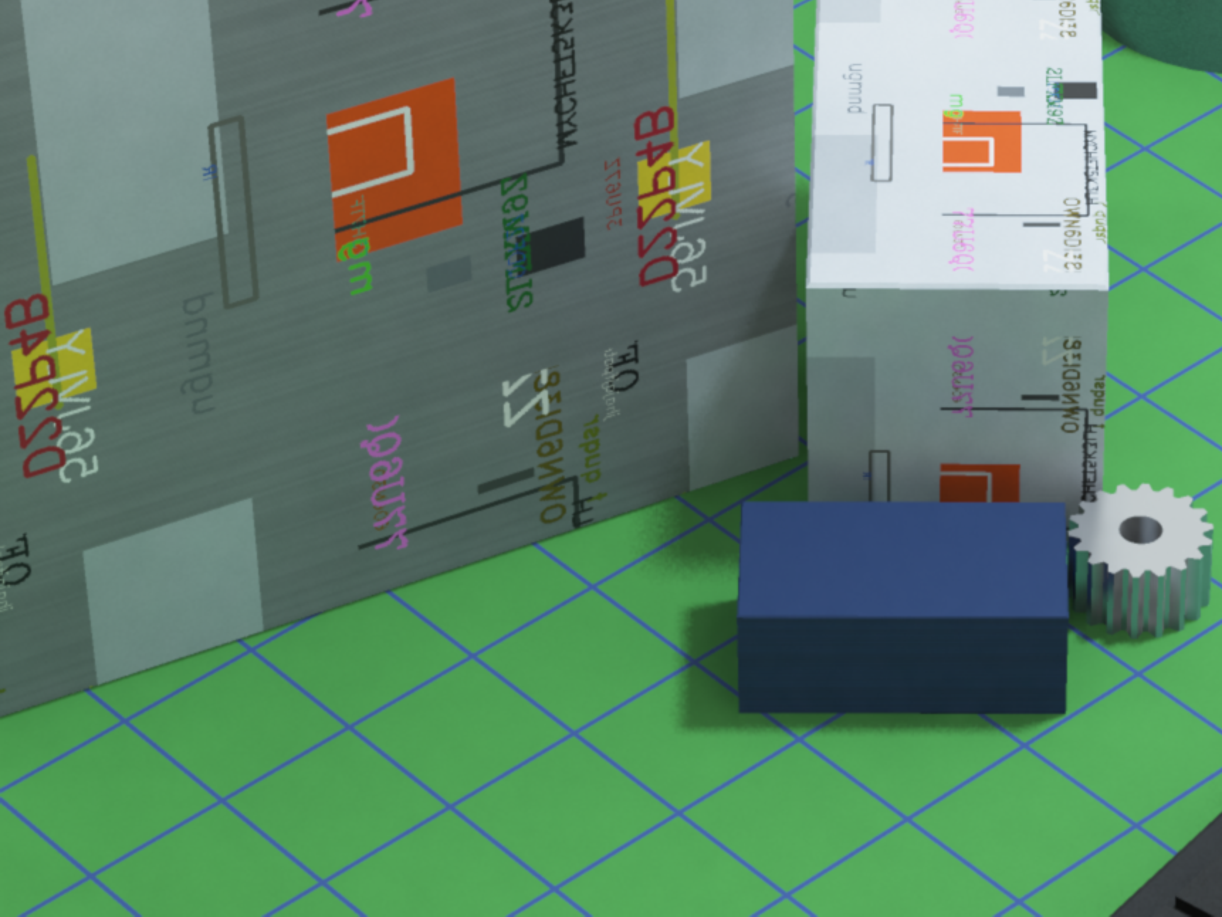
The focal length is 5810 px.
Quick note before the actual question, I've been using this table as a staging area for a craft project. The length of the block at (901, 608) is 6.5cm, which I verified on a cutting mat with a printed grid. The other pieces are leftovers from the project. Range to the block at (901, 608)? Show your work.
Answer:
Actual span ≈ 6.5 cm (as stated)
Edge pixels: (737, 607), (1068, 607)
Apparent span = 1068 - 737 = 331 px
Depth = focal length * actual span / apparent span = 5810 * 6.5 / 331 = 114.1 cm
